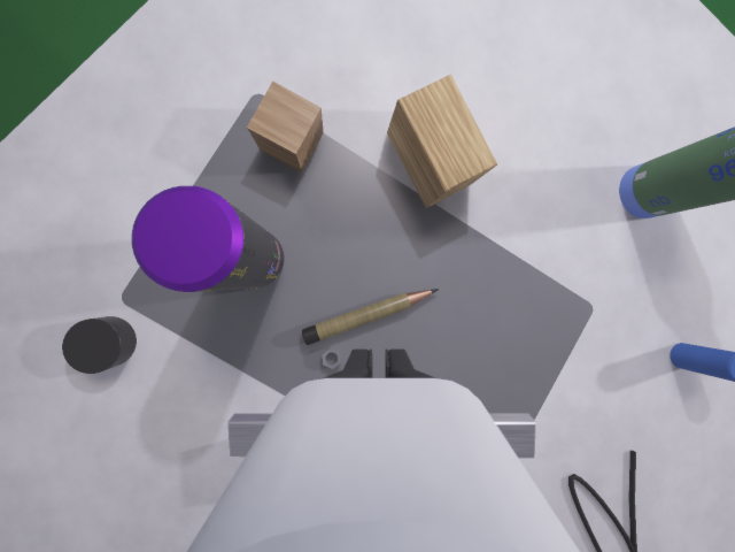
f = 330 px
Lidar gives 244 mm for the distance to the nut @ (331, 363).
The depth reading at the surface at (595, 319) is 269 mm.
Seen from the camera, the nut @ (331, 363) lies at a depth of 244 mm.
